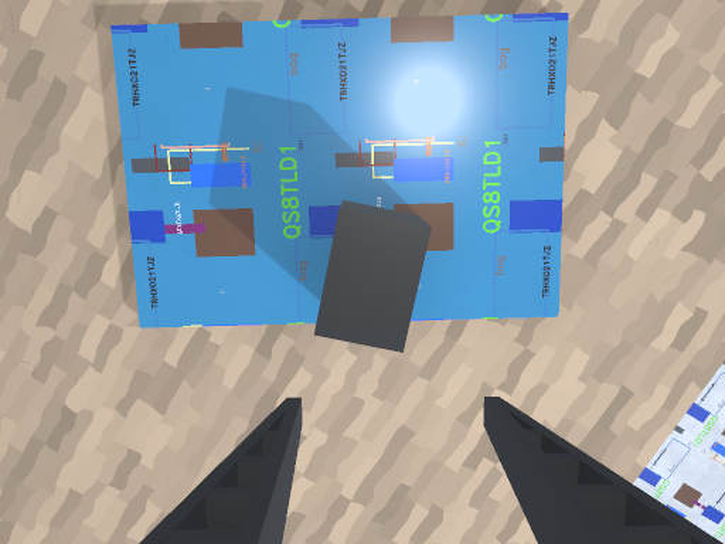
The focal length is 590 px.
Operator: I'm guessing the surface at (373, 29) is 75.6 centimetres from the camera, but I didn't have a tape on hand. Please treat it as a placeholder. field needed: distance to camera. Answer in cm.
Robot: I'd estimate 27.6 centimetres.
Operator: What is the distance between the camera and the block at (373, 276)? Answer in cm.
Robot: Maybe 23.9 centimetres.
